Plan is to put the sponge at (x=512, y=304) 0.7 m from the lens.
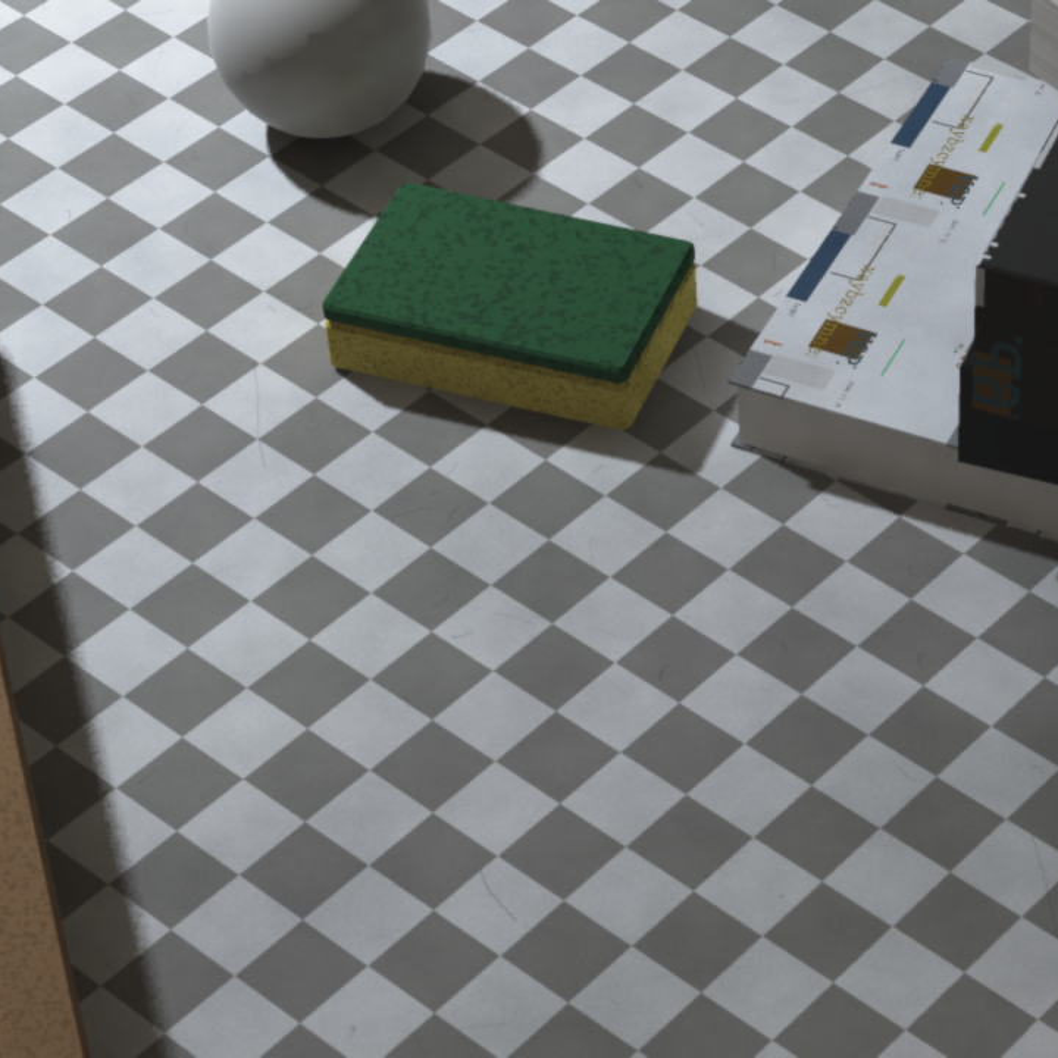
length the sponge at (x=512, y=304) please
The overall length of the sponge at (x=512, y=304) works out to 0.096 m.
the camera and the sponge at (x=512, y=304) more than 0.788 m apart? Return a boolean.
true
